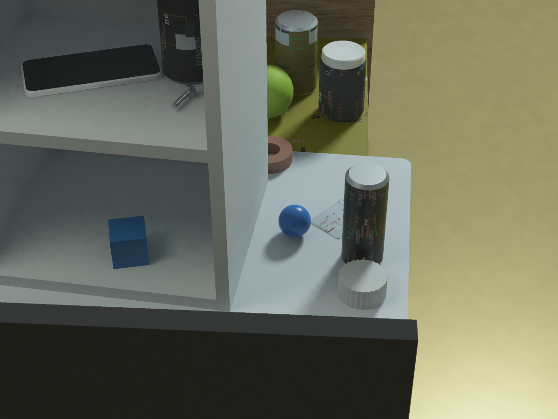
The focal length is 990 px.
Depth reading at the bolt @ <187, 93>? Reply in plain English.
Depth: 1.116 metres.
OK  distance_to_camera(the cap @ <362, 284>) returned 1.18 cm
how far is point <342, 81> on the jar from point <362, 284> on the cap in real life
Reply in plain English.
roughly 0.395 metres
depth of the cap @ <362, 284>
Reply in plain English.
I think there's been a mix-up: it looks like 1.18 metres, not 1.18 cm.
